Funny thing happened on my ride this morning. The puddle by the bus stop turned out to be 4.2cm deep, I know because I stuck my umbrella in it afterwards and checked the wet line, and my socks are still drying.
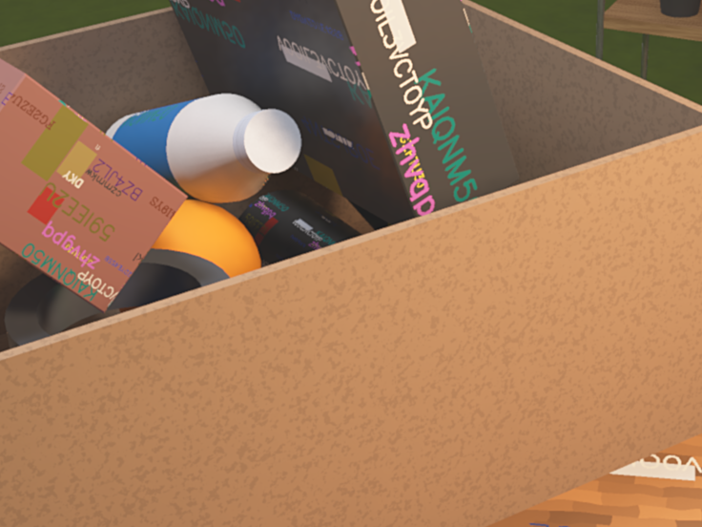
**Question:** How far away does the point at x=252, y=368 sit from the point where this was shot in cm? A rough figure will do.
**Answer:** Approximately 65cm.

